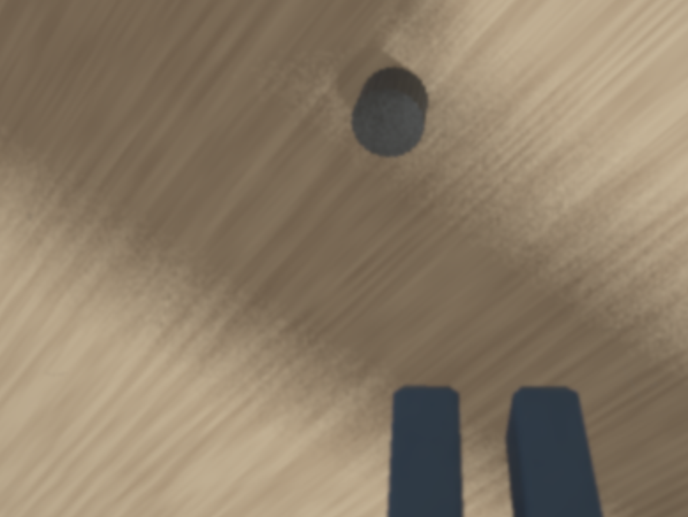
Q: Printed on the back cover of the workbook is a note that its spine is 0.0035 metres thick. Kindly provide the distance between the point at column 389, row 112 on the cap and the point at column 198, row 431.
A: roughly 0.198 metres
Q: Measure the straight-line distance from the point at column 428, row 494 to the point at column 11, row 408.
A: roughly 0.291 metres
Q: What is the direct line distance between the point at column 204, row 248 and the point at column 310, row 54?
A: roughly 0.092 metres
